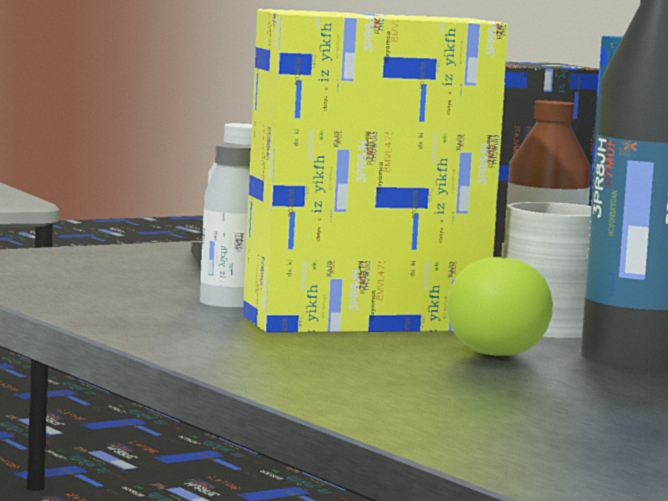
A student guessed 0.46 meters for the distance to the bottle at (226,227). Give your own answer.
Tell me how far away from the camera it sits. 1.53 meters
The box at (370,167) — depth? 1.45 meters
